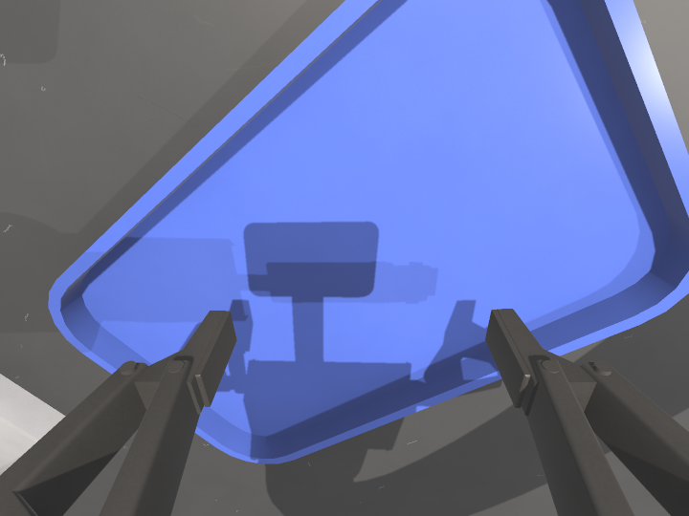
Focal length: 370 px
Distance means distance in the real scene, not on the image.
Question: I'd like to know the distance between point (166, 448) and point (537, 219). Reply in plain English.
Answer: That's roughly 0.15 metres.

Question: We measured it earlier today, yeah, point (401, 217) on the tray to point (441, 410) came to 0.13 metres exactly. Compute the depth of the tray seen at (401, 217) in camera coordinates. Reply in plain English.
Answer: 0.16 metres from the camera.

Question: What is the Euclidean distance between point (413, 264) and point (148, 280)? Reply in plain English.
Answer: Straight line: 0.13 metres.

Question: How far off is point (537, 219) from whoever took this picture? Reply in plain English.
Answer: The camera is 0.15 metres from point (537, 219).

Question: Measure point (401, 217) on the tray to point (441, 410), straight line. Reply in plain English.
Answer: Straight line: 0.13 metres.

